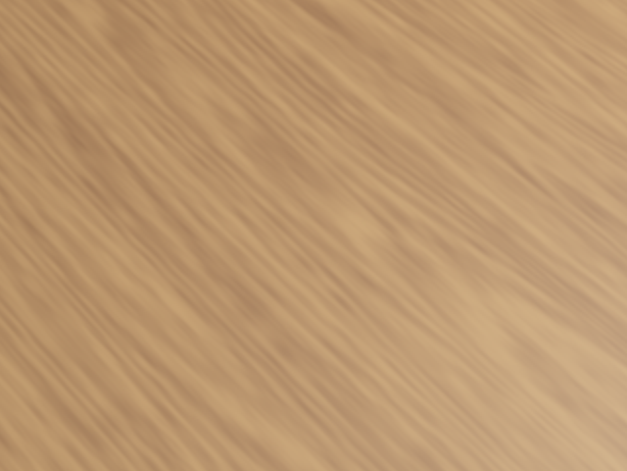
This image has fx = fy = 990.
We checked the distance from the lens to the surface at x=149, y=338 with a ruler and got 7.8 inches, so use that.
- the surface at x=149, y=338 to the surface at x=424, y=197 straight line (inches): 2.6
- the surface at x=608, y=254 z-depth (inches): 8.2
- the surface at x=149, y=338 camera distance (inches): 7.8
